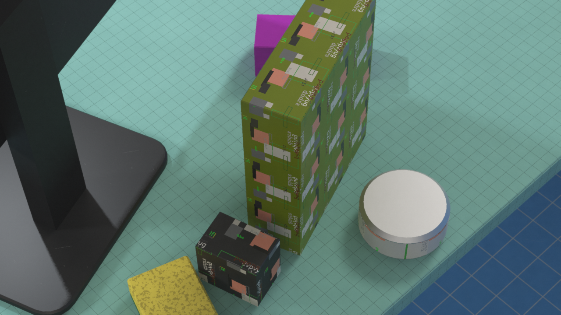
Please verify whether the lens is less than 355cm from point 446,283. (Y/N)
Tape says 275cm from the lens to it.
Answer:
Y
